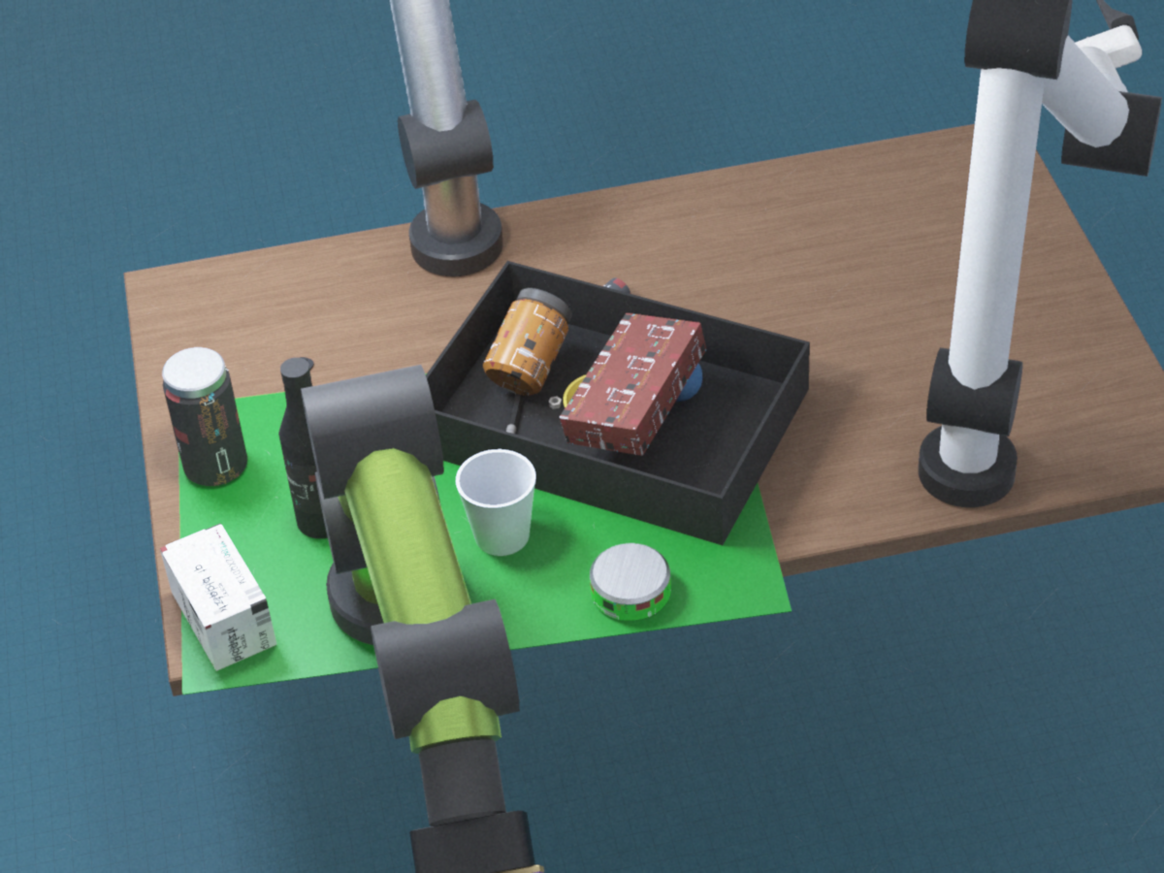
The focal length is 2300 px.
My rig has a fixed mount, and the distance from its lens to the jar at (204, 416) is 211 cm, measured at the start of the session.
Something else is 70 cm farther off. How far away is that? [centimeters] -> 281 cm
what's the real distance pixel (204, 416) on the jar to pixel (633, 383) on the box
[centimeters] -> 40 cm
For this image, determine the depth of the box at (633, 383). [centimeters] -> 213 cm
